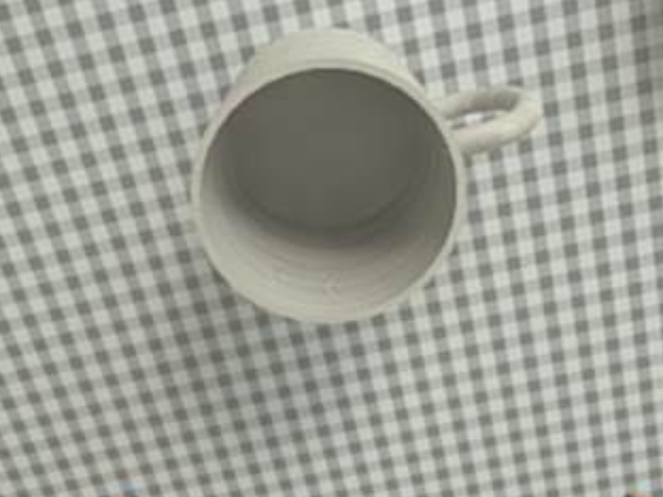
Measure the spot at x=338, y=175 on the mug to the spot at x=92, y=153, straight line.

Roughly 11.1 cm in a straight line.

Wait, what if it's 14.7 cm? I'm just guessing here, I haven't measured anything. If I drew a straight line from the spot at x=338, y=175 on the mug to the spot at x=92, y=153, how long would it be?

I get 11.1 cm.

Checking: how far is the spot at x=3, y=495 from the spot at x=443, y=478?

Estimated: 23.5 cm.

